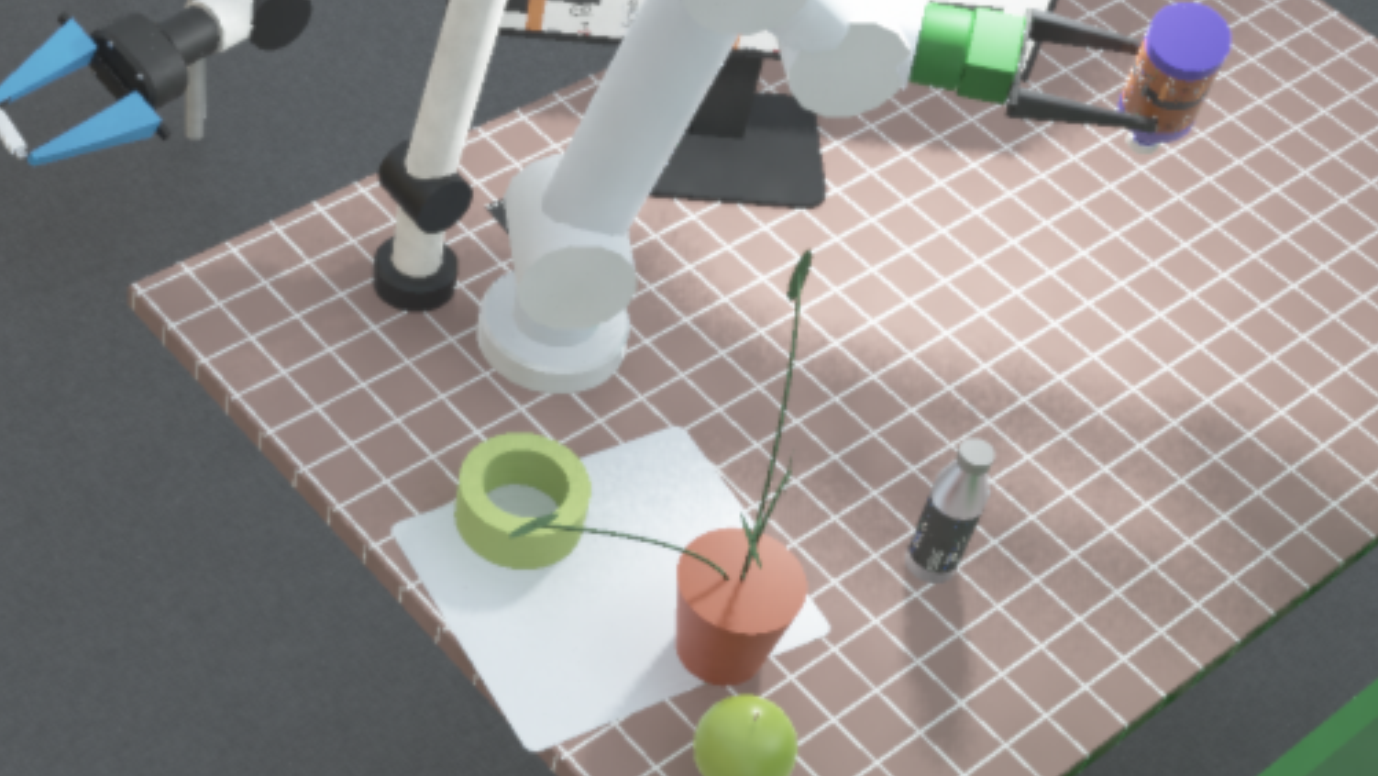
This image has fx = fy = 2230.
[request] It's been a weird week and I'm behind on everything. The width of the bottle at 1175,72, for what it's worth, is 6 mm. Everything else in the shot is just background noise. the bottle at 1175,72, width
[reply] That 6 mm doesn't fit this picture. I'd estimate 6 cm.
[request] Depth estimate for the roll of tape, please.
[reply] 196 cm.
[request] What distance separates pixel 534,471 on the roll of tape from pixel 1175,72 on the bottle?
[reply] 64 cm.
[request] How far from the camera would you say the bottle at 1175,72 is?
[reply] 185 cm.
